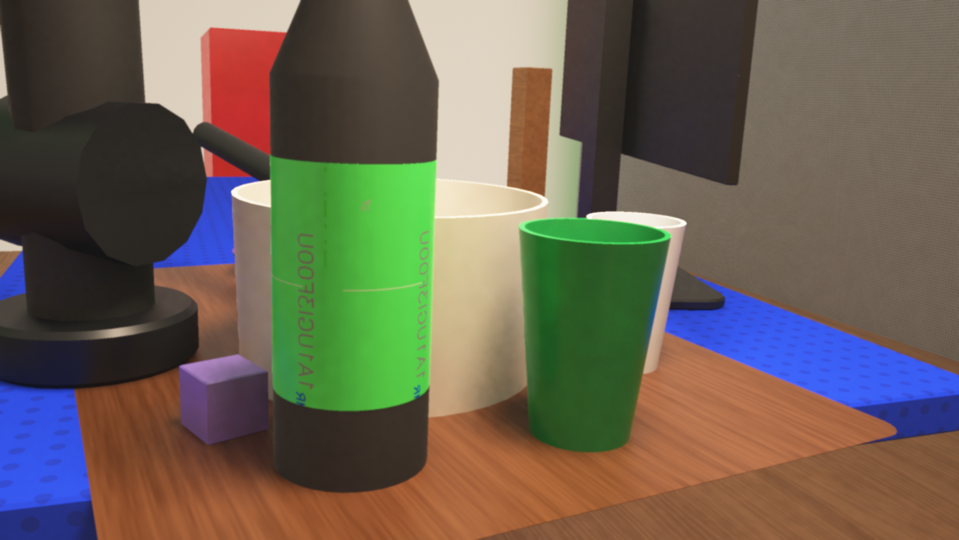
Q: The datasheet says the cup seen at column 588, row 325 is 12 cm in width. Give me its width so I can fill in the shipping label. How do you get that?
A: Physical span = 12.0 cm (as stated)
There's nothing to calculate: the width is 12.0 cm.
